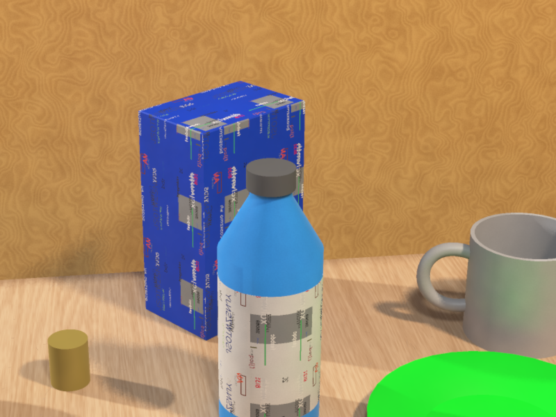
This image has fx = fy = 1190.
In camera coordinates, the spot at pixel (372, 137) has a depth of 1101 mm.
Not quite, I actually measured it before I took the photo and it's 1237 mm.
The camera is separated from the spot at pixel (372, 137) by 1237 mm.
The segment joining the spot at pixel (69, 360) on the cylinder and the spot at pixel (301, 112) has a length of 274 mm.
